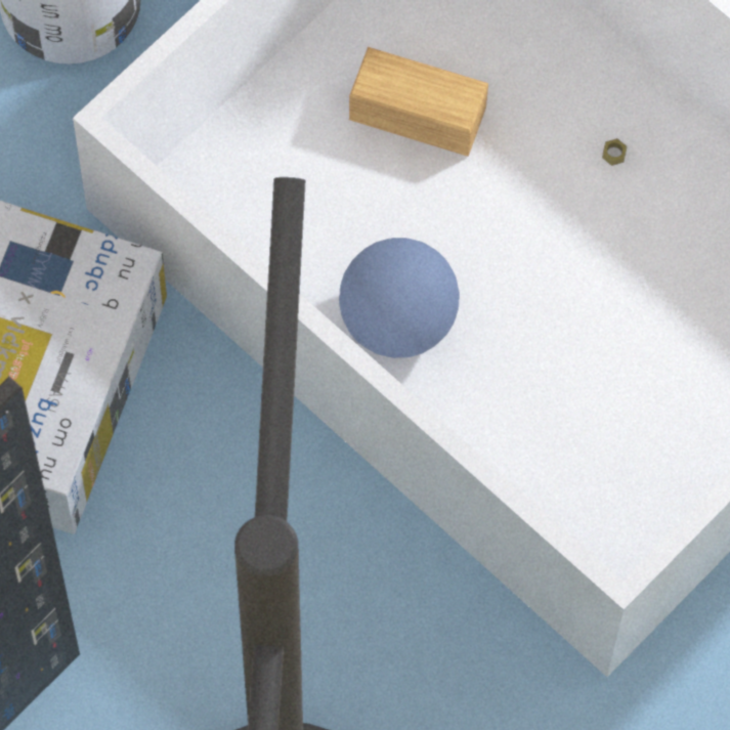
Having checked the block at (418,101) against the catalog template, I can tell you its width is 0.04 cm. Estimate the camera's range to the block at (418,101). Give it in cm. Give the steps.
0.04 cm can't be right, so I'll go by the picture.
Actual size ~ 4.3 cm
Edges: (406, 137), (428, 65)
Apparent size = sqrt((428 - 406)**2 + (137 - 65)**2) = 75 px
Focal length ~ 3670 px
Depth = focal length * actual size / apparent size = 3670 * 4.3 / 75 = 210.4 cm
